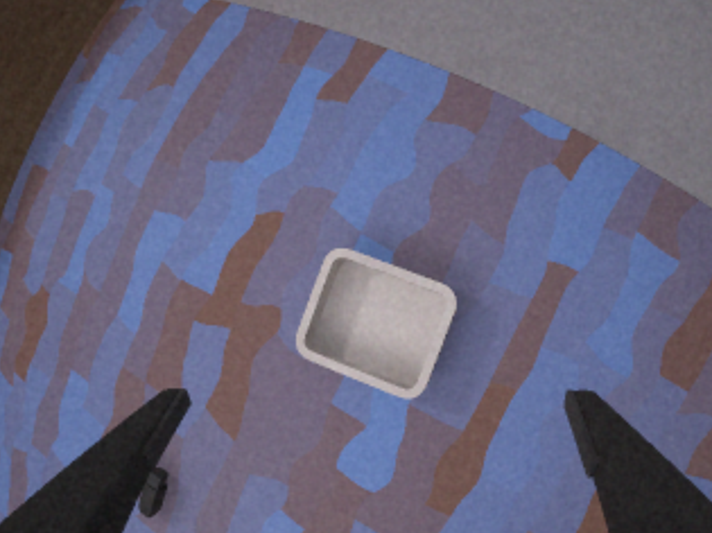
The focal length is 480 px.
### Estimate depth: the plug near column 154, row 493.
0.333 m

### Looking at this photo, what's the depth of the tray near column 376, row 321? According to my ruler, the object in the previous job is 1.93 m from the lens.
0.323 m

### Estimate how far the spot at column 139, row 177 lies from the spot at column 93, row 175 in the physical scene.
0.061 m

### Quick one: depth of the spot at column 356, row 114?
0.35 m

